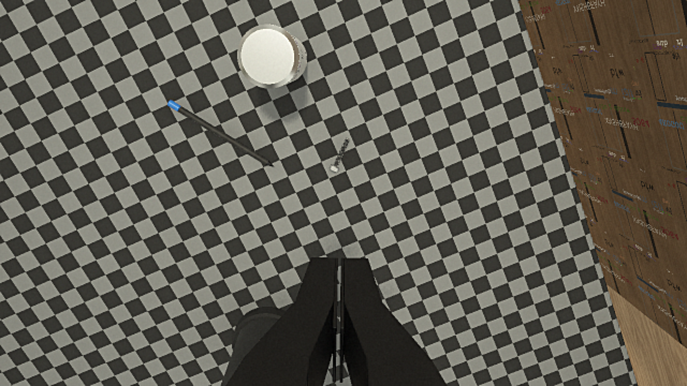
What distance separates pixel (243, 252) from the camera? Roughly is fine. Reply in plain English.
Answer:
The camera sees pixel (243, 252) at a depth of 0.59 m.
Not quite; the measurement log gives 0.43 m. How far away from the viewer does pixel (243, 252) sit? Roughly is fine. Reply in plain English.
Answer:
The depth of pixel (243, 252) is 0.43 m.
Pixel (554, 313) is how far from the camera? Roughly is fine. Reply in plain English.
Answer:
The scene depth at pixel (554, 313) is 0.45 m.
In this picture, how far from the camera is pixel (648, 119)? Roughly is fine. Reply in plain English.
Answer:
The depth of pixel (648, 119) is 0.59 m.
